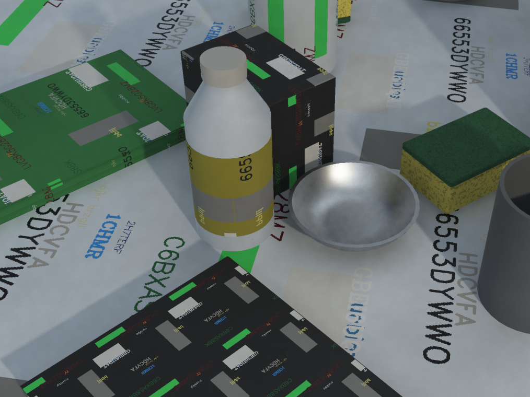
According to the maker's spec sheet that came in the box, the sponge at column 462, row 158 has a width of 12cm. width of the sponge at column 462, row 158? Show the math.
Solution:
Actual size ≈ 12.0 cm (given)
There's nothing to calculate: the width is 12.0 cm.
